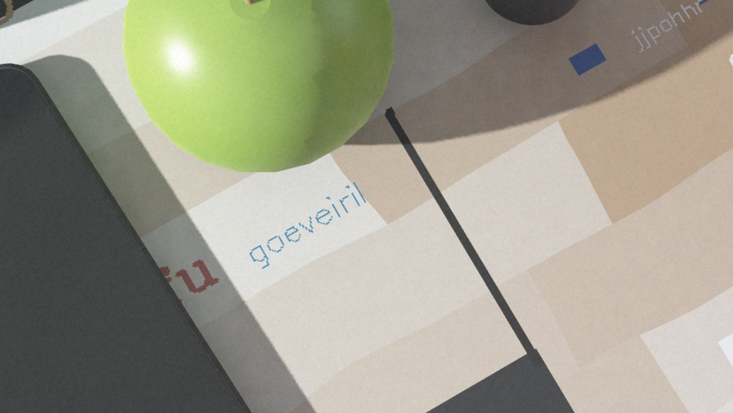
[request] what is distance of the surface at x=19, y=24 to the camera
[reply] Depth: 0.604 m.
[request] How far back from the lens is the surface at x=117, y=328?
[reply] It's about 0.577 m away.
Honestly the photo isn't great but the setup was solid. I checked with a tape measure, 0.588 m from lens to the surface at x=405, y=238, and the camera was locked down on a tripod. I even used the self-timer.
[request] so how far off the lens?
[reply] I'll go with the given 0.588 m.
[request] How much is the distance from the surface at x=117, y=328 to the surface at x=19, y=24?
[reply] I get 0.093 m.
